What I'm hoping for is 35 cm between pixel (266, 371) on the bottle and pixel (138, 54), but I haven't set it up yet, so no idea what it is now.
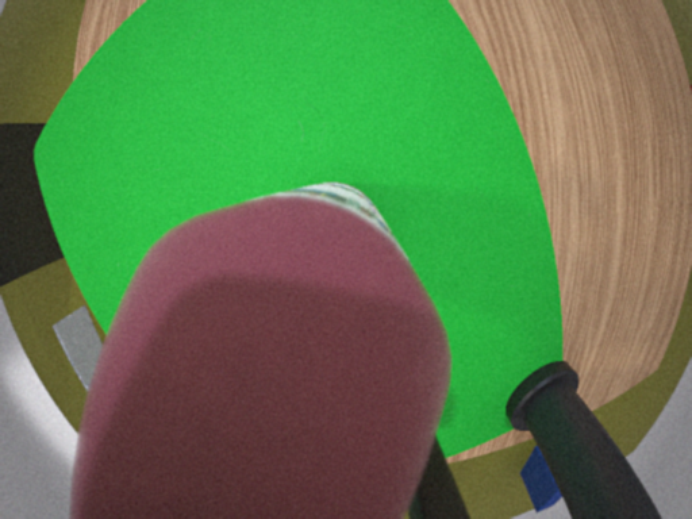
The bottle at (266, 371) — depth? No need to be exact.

about 2 cm

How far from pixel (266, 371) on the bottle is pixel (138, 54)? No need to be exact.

about 27 cm

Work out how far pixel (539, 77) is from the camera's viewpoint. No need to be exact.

about 14 cm

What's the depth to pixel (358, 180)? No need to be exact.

about 17 cm

